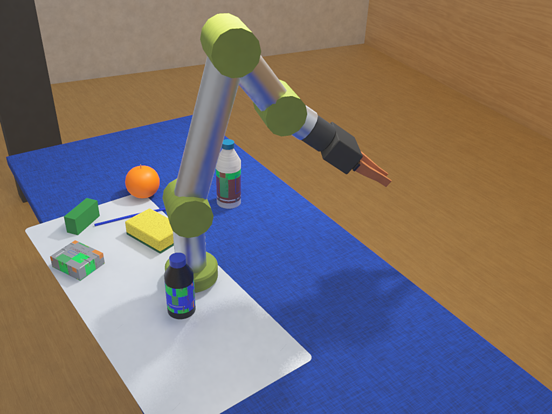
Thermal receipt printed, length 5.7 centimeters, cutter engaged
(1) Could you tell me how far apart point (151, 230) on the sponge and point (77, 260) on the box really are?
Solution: 16.8 centimeters
